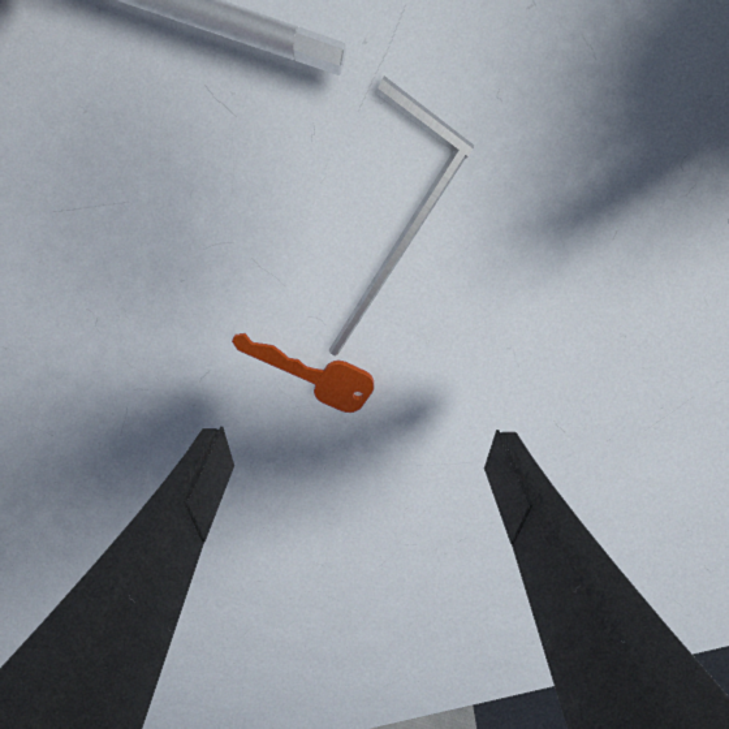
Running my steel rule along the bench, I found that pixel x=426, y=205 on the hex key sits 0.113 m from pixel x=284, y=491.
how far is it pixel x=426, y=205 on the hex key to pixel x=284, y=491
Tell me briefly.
The 3D distance between pixel x=426, y=205 on the hex key and pixel x=284, y=491 comes to 0.113 m.
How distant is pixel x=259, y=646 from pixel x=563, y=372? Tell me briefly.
Between pixel x=563, y=372 and pixel x=259, y=646, the distance is 0.253 m.
